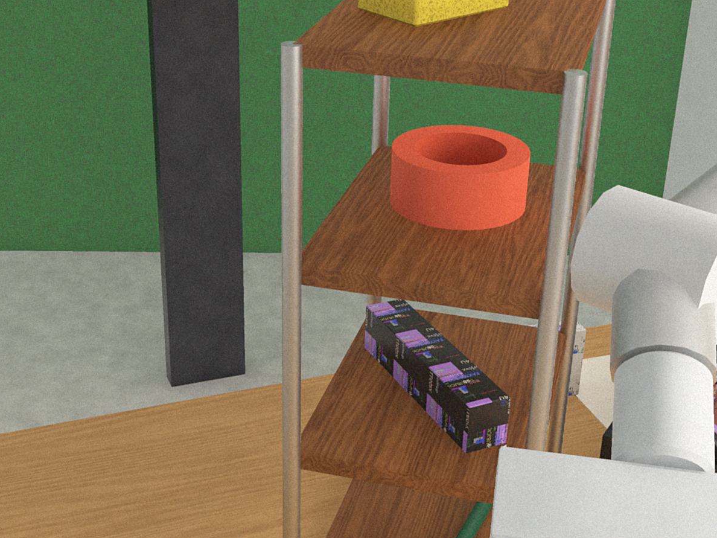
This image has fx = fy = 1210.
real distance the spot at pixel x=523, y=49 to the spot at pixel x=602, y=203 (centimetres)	21.9
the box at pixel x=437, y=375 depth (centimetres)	99.8
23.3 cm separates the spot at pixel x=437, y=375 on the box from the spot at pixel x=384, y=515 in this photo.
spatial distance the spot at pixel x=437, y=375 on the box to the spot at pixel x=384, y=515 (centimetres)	23.3
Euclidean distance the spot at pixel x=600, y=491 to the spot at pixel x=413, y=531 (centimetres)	62.1
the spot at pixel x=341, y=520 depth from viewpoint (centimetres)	116.3
